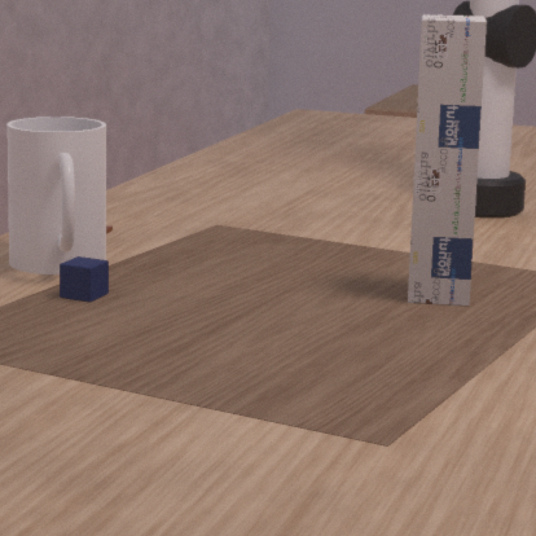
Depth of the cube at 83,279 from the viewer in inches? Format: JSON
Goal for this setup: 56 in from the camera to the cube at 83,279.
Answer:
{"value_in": 41}
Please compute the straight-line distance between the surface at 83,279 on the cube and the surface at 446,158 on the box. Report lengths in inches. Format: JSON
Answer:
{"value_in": 10.7}
